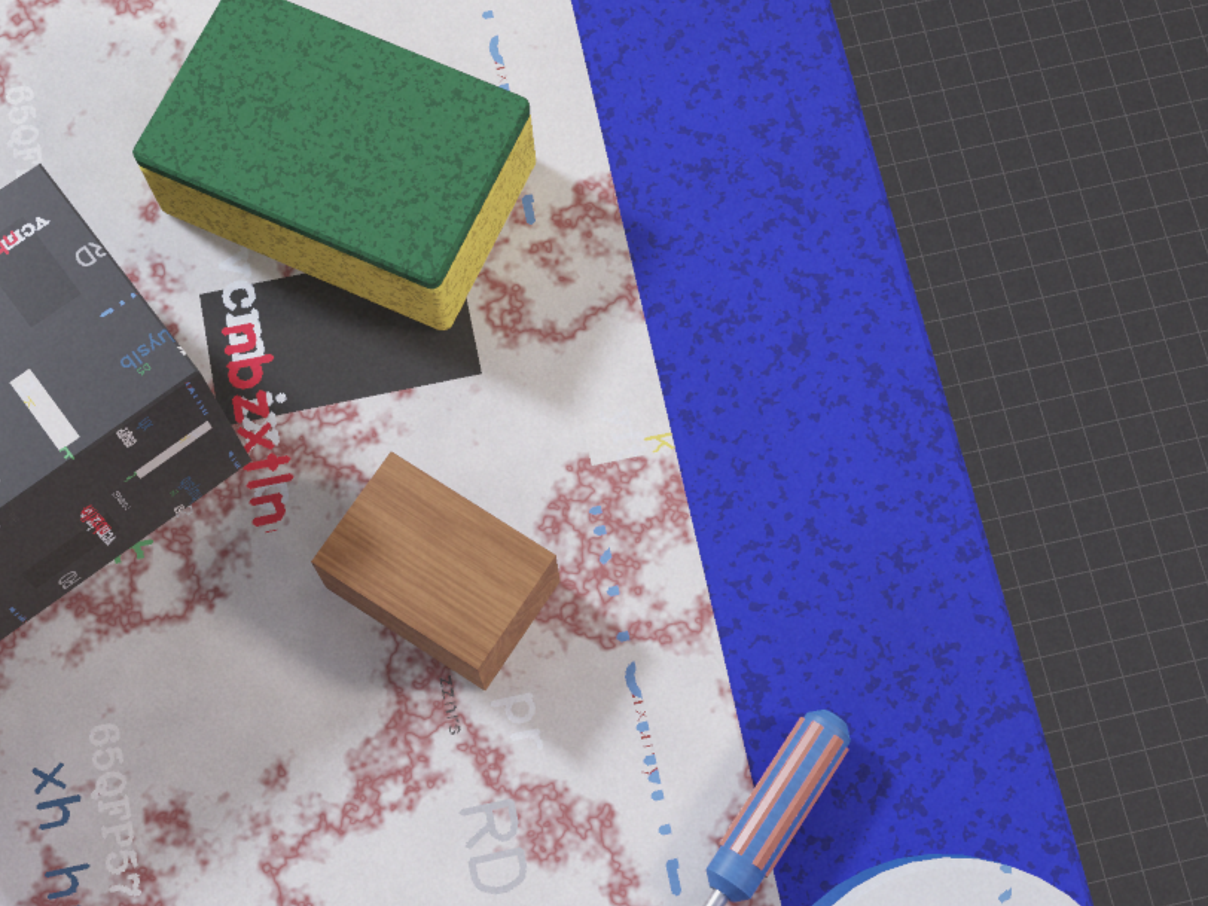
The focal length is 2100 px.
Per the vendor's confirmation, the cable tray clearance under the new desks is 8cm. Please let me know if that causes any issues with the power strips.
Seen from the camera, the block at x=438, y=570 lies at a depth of 54cm.
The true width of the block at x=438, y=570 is 4cm.
